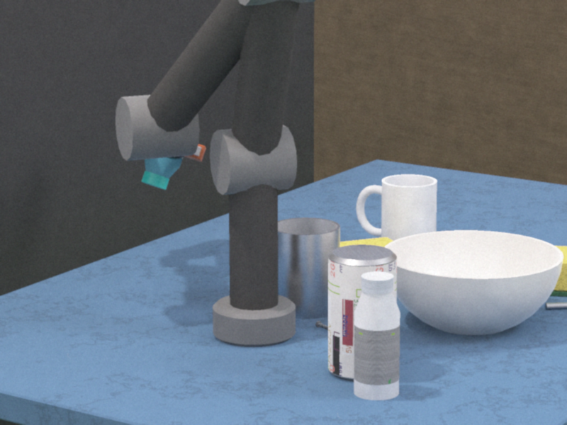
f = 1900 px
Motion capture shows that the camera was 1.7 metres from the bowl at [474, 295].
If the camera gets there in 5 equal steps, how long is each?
0.34 metres
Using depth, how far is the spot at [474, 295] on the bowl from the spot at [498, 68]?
roughly 3.23 metres
